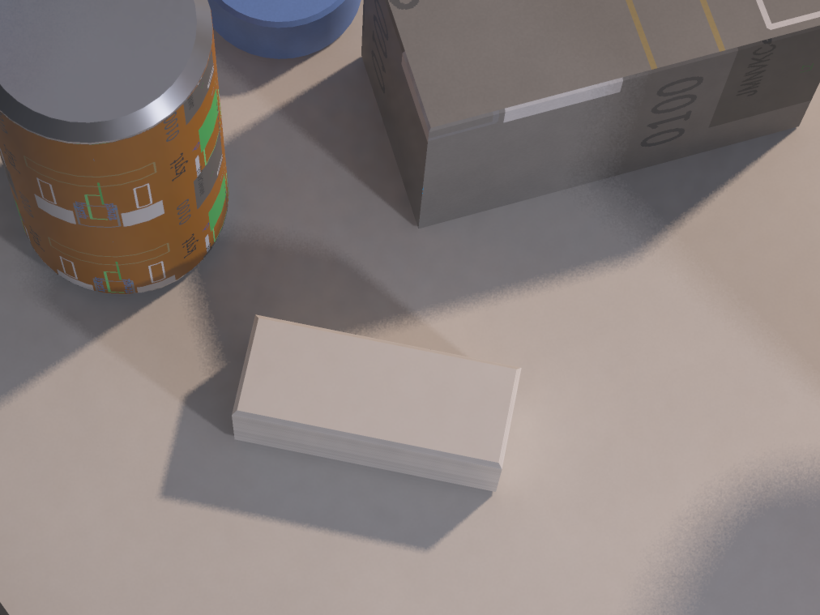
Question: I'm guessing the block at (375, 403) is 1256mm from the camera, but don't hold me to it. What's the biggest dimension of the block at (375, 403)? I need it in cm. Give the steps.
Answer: Depth ≈ 67.2 cm
Edges: (241, 376), (509, 429)
Size in pixels = √((509 - 241)² + (429 - 376)²) = 273 px
Focal length ≈ 2260 px
Physical size = depth · size in pixels / focal length = 67.2 · 273 / 2260 = 8.1 cm
